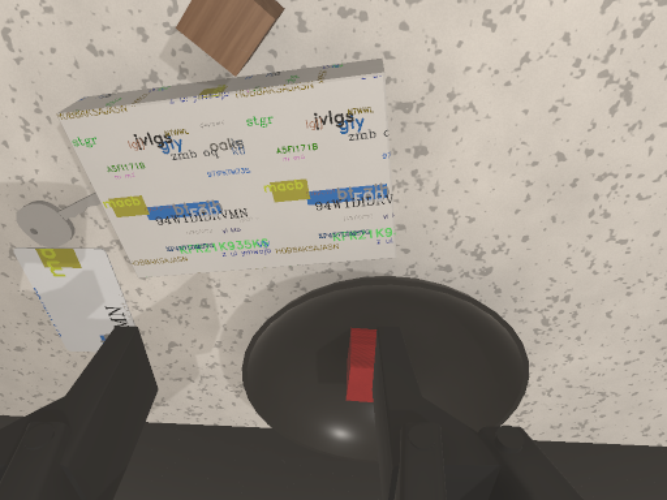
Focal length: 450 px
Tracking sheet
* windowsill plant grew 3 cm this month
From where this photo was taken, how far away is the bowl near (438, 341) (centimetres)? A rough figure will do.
28 cm

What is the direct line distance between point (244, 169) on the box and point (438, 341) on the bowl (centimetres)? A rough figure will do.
16 cm

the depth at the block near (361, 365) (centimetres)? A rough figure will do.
25 cm

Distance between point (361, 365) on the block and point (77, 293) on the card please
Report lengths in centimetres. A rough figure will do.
18 cm

